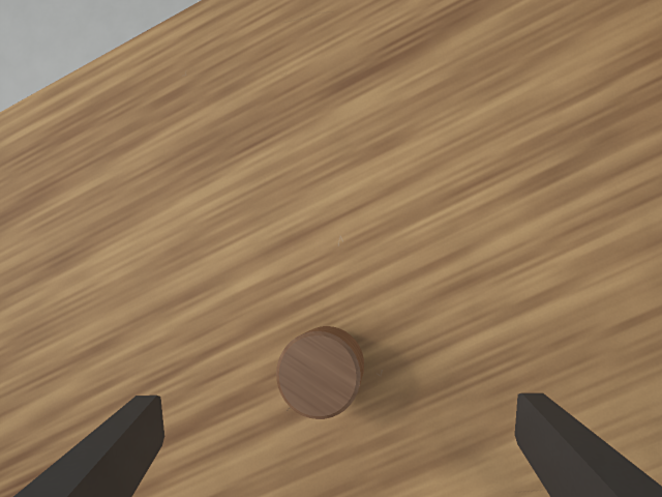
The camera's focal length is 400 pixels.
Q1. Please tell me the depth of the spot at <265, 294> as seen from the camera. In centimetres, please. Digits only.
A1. 16.7

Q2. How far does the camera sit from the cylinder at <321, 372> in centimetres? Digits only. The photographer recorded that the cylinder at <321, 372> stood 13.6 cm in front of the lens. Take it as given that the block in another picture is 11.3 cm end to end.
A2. 13.6

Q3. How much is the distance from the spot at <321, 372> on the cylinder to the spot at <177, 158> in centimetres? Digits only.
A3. 11.4

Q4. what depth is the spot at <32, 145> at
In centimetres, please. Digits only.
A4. 19.1

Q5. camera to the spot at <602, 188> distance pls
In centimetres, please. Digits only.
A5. 15.1

